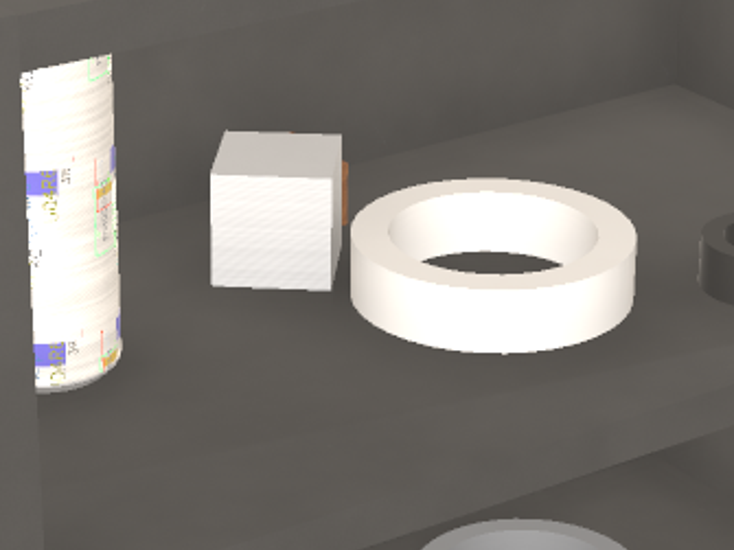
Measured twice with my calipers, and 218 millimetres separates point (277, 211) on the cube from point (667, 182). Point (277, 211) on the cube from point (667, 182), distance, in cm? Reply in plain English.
Based on your figure, 21.8 centimeters.

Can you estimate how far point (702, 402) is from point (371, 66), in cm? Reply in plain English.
I get 28.4 centimeters.

